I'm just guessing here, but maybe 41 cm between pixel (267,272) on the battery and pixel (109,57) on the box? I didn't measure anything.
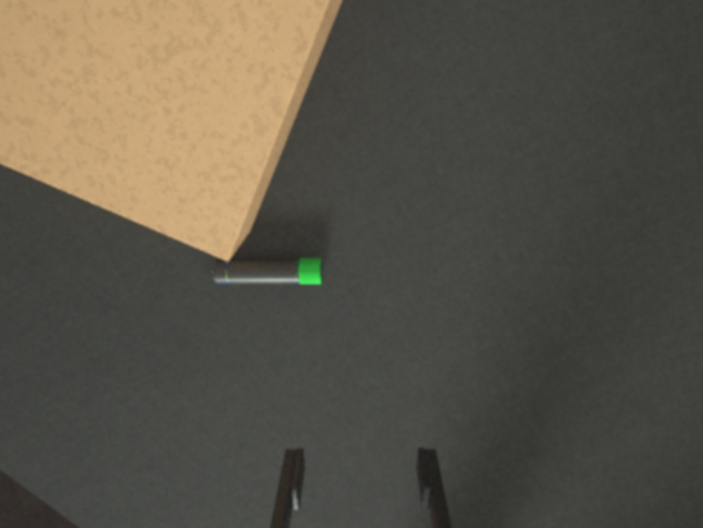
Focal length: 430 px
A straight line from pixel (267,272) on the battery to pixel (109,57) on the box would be 8.6 cm long.
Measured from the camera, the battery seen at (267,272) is 17.7 cm away.
